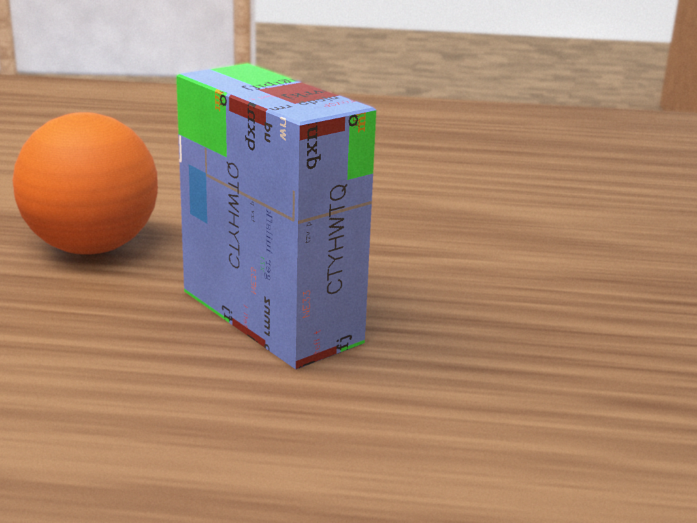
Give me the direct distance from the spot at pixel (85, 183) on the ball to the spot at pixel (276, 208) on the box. My estimate is 9.6 centimeters.
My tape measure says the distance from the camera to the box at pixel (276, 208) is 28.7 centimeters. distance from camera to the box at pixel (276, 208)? 28.7 centimeters, going by the figure you gave.
